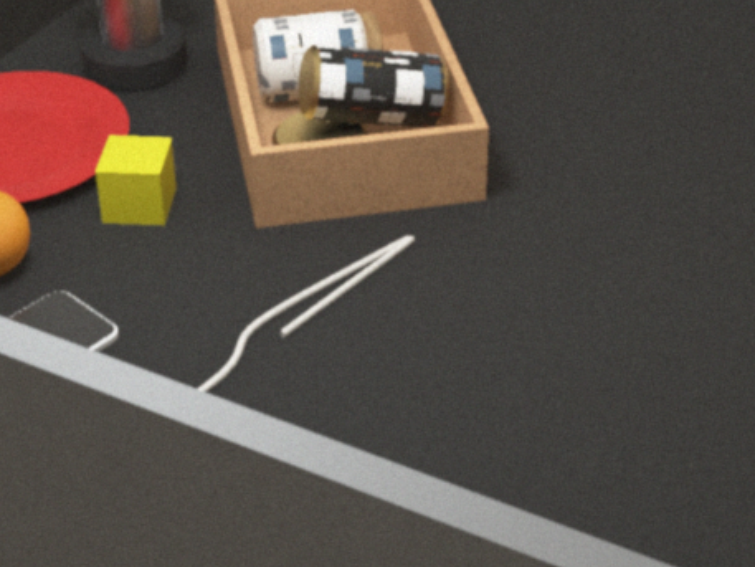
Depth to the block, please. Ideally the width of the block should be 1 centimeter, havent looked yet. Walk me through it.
Actual size: about 6.3 cm
Edges: (98, 180), (174, 180)
Size in the image = 174 - 98 = 76 px
Focal length: about 1540 px
Depth = focal length * actual size / size in the image = 1540 * 6.3 / 76 = 127.7 cm
